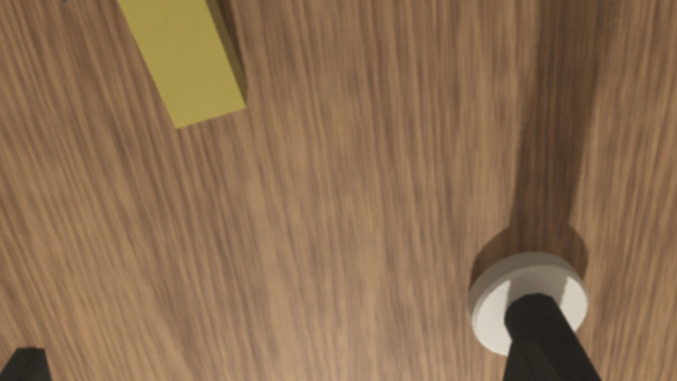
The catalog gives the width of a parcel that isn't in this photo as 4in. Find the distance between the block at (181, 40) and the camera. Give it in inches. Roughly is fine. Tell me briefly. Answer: About 14in.
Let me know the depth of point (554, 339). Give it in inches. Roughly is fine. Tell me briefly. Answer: About 17in from the camera.
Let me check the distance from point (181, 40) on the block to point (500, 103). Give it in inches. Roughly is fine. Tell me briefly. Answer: Approximately 8in.
